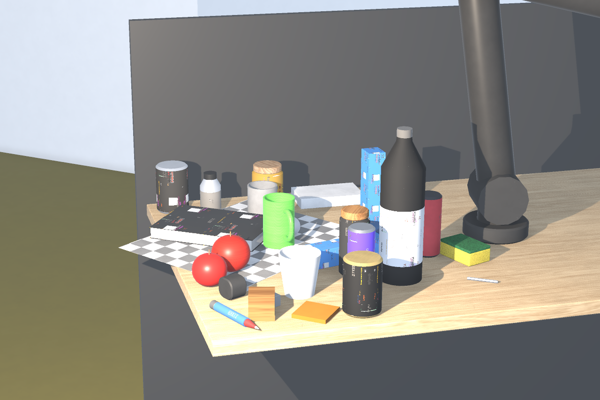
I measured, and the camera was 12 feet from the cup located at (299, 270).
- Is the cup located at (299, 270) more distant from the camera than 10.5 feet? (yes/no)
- yes
